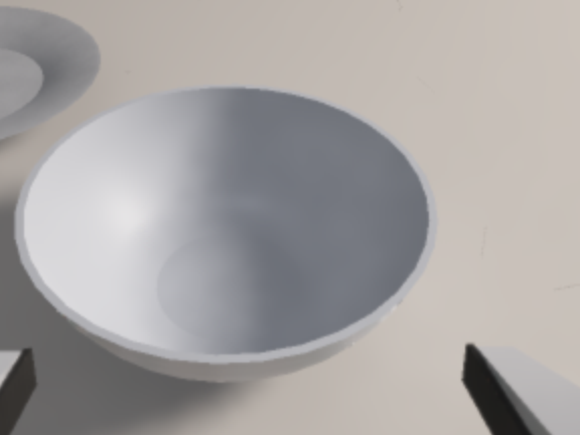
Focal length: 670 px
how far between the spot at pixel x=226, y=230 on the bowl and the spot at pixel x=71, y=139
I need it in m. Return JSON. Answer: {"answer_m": 0.078}
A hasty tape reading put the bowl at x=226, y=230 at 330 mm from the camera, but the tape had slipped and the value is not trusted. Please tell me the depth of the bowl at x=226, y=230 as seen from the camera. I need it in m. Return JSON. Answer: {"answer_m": 0.302}
